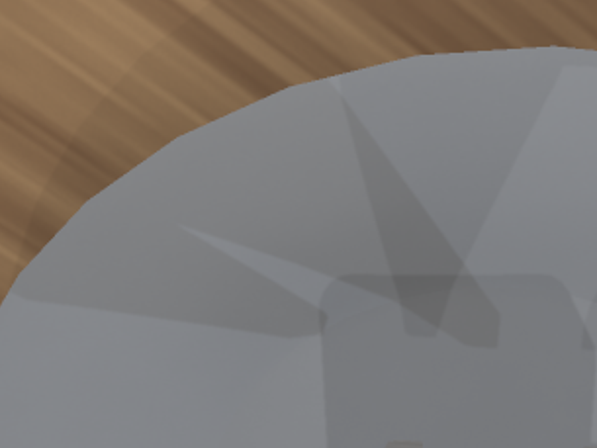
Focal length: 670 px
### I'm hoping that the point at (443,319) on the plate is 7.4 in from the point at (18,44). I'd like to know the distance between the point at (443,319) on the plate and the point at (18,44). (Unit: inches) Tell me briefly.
That's roughly 3.3 in.

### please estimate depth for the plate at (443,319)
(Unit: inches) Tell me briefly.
Roughly 4.5 in from the viewpoint.

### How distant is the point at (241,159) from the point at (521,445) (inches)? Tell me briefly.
Looks like 2.9 in.

